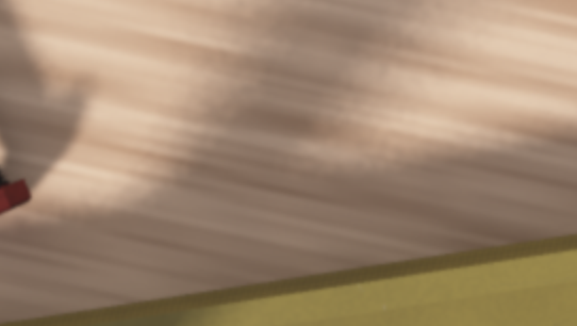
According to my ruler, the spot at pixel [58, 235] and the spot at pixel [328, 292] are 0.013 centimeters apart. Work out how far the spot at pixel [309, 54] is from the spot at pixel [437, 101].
That's roughly 1.9 centimeters.

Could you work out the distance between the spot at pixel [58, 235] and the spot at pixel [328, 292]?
0.013 centimeters can't be right. It looks like about 4 centimeters.

